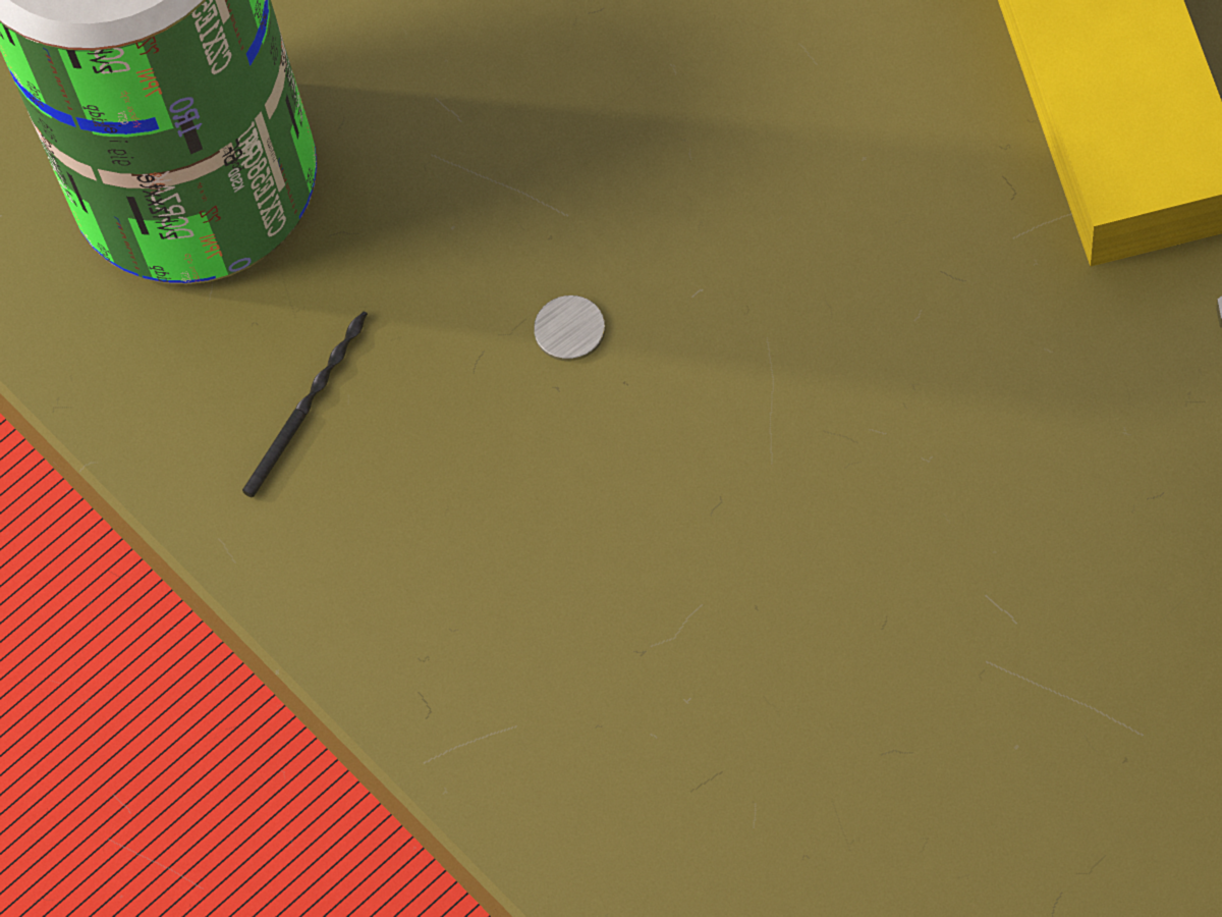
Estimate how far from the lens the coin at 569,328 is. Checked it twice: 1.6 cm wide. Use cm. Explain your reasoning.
True span = 1.6 cm (your figure)
Opposite edges: (534, 328), (604, 328)
Span in the image = 604 - 534 = 70 px
Focal length ≈ 3490 px
Depth = focal length × true span / span in the image = 3490 × 1.6 / 70 = 79.8 cm
